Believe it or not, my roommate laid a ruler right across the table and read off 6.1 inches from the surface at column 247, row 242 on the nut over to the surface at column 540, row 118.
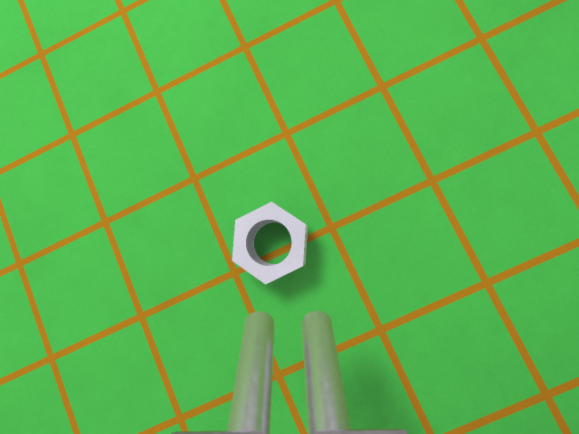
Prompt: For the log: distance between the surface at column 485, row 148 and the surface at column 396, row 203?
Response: ~2 inches

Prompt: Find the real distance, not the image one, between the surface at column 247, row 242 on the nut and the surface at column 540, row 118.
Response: 6.1 inches

